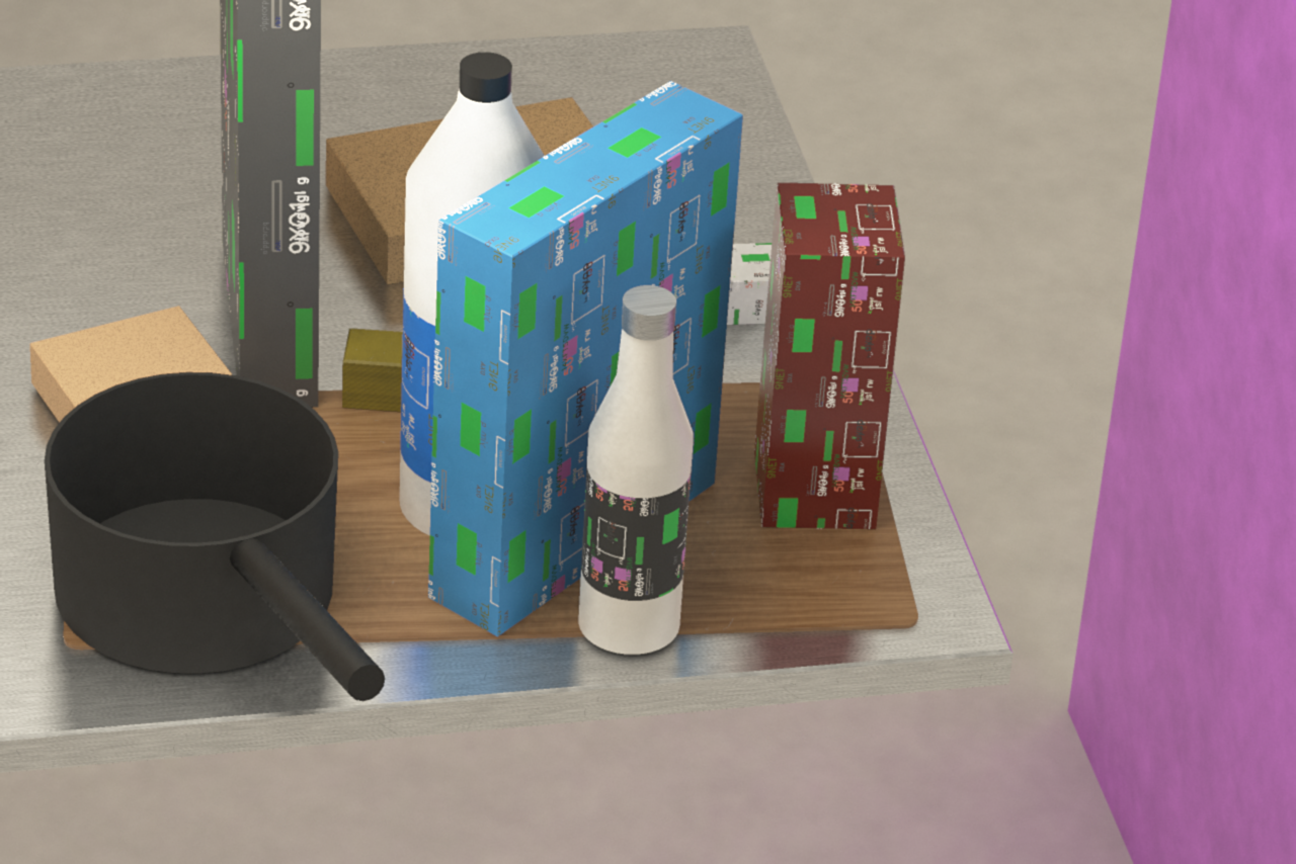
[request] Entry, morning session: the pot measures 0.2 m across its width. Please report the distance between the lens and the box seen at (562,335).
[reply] 2.86 m from the camera.
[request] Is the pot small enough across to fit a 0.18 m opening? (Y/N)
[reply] N.
